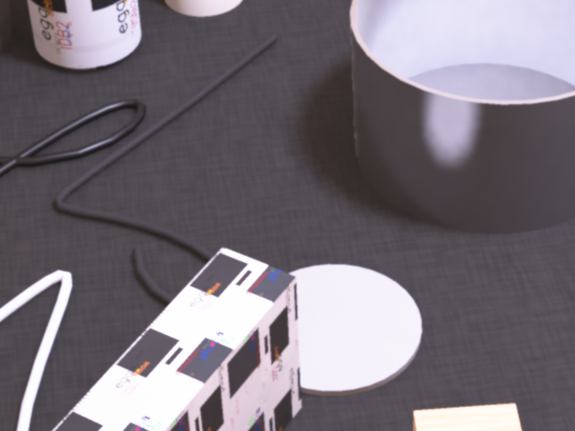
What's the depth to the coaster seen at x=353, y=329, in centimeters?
81.7 centimetres
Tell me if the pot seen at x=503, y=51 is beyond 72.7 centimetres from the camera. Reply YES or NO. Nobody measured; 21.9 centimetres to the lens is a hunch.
YES
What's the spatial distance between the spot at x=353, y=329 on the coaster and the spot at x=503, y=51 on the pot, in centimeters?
26 centimetres
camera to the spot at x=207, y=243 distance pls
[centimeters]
87.9 centimetres
